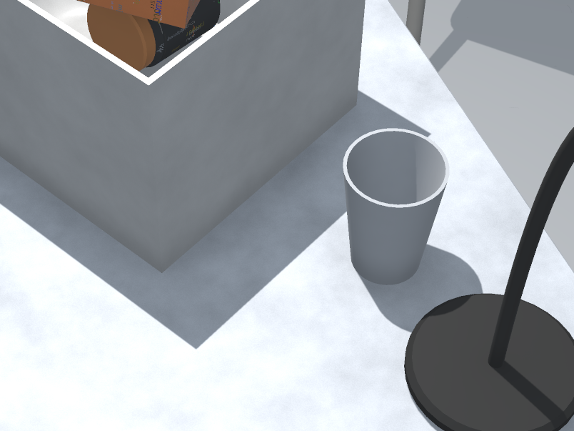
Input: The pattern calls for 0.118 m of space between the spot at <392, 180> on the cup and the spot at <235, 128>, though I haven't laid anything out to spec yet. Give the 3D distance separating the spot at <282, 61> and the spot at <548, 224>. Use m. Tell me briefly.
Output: Roughly 1.337 m in a straight line.
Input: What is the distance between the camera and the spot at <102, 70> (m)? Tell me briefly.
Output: Depth: 1.073 m.
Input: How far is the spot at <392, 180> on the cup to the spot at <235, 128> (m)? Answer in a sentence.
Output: That's roughly 0.137 m.
